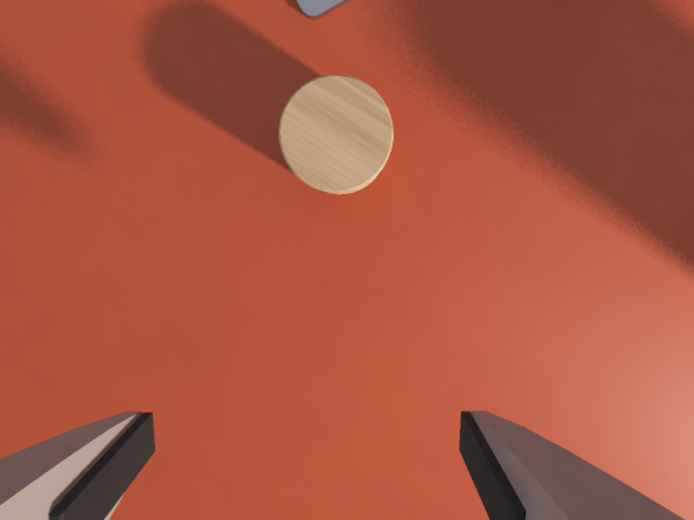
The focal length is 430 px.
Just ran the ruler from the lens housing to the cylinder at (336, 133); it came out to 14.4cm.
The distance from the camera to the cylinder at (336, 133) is 14.4cm.
